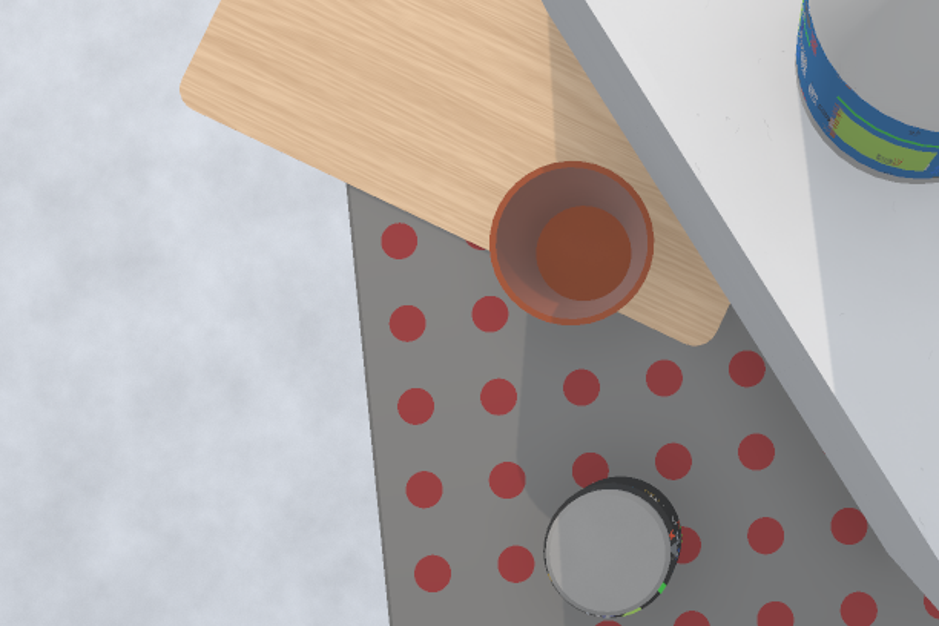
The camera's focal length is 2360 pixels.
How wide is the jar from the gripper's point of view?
About 6.6 cm across.
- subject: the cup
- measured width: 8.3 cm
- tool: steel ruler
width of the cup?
No need to estimate: it's 8.3 cm.
